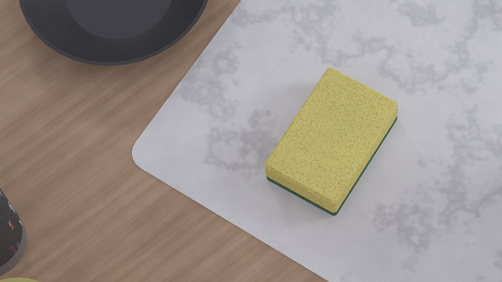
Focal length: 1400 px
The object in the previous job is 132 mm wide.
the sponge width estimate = 63 mm
